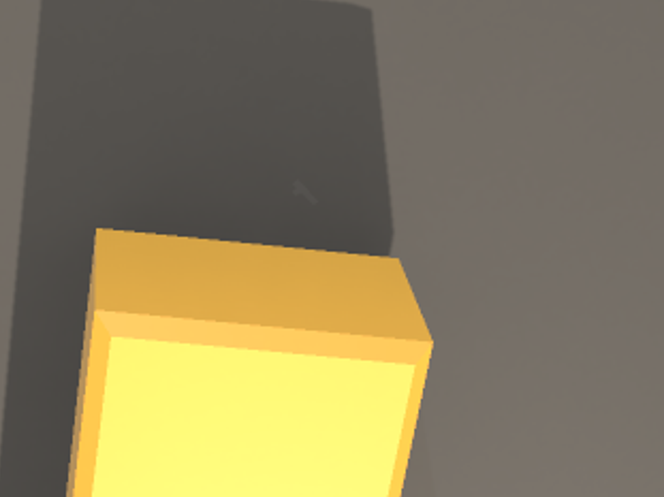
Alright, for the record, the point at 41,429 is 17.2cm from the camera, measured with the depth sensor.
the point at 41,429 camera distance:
17.2cm
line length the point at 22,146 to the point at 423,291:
4.6cm
